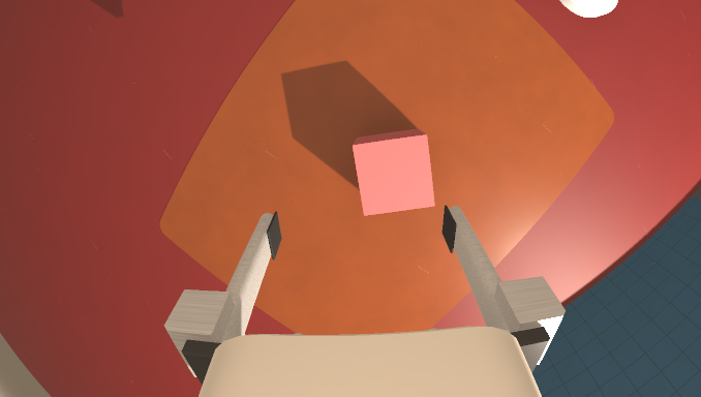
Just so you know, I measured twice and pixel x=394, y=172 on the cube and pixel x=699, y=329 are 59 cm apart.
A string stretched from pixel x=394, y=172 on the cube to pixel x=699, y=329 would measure 59 cm.
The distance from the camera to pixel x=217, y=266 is 37 cm.
